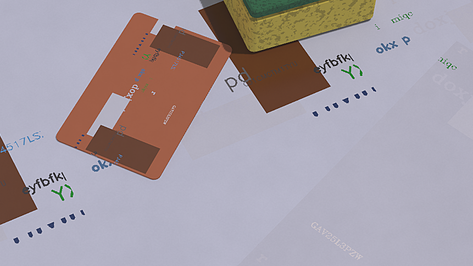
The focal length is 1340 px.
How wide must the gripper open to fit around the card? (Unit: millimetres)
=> About 54 millimetres.
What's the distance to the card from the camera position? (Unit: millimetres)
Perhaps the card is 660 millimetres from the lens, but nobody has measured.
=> About 641 millimetres.
